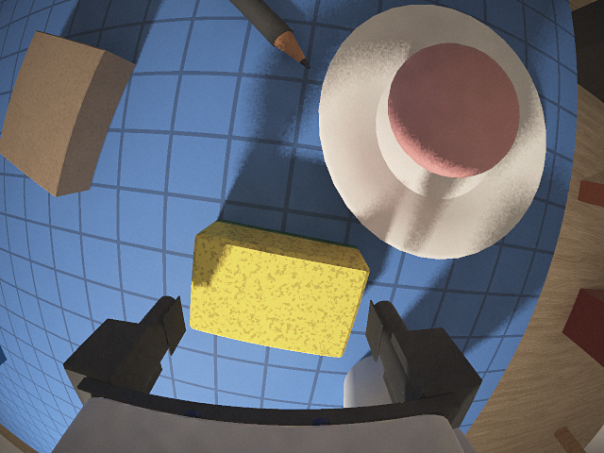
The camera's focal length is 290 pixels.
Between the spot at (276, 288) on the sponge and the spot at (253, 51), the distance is 13.7 centimetres.
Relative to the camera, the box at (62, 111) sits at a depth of 12.3 centimetres.
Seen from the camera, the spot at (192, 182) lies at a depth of 17 centimetres.
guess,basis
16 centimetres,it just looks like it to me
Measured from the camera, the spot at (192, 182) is 17 centimetres away.
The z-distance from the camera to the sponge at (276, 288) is 14.3 centimetres.
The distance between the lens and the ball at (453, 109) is 9.4 centimetres.
